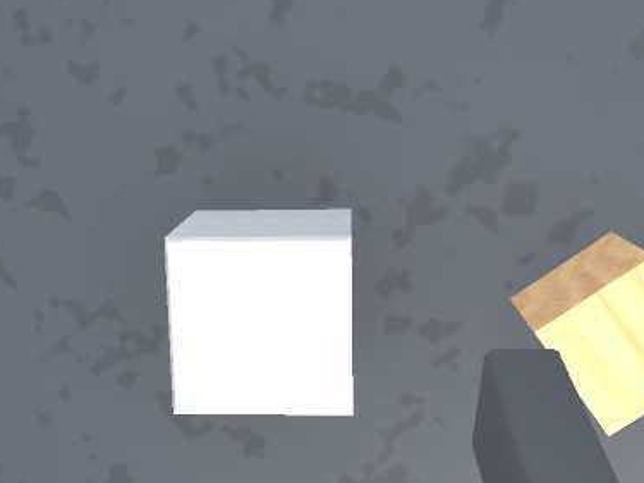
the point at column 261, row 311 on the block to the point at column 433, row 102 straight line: 6.2 cm
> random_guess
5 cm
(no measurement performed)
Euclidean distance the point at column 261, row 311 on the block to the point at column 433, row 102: 6.2 cm
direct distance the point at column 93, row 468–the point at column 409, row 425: 7.7 cm
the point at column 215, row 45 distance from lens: 18.5 cm
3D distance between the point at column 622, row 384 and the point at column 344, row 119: 7.8 cm
